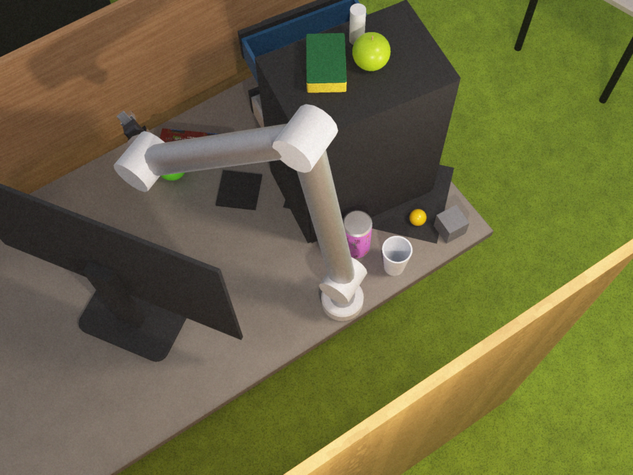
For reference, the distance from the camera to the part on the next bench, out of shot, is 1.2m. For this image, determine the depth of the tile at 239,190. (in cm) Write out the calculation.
True size ≈ 9.7 cm
Endpoints: (219, 187), (258, 192)
Size in pixels = √((258 − 219)² + (192 − 187)²) = 39 px
Focal length ≈ 750 px
Distance from the camera = focal length × true size / size in pixels = 750 × 9.7 / 39 = 186.5 cm
